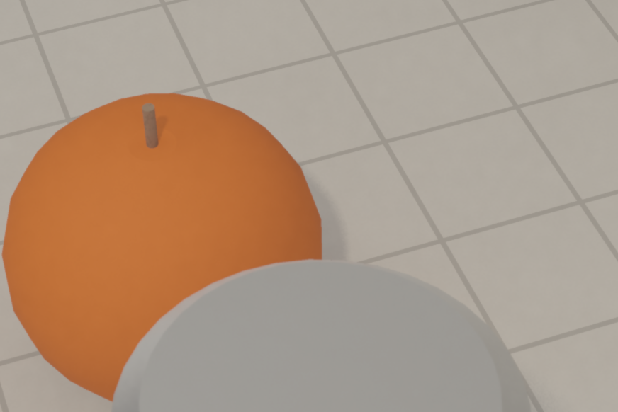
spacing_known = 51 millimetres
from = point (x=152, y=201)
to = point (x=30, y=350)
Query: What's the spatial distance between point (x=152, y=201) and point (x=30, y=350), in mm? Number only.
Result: 51
